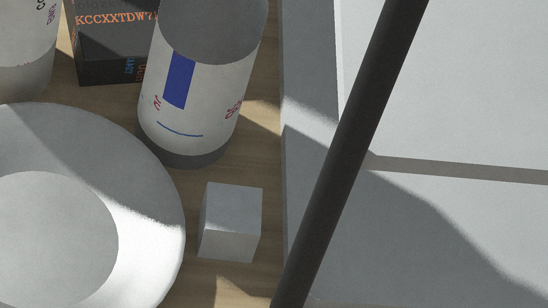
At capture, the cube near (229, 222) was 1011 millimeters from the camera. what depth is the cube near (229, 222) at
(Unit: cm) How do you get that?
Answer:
Distance ≈ 101.1 cm, as given
There's nothing to calculate: the depth is 101.1 cm.
